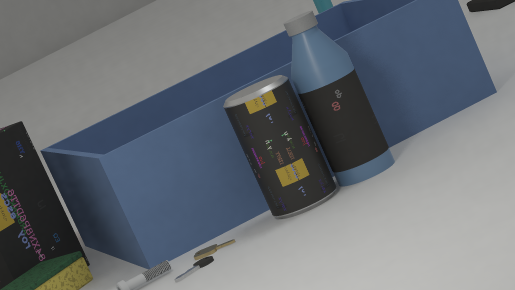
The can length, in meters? 0.13
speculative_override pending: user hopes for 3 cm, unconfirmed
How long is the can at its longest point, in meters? 0.13
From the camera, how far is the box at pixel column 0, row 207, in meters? 1.74
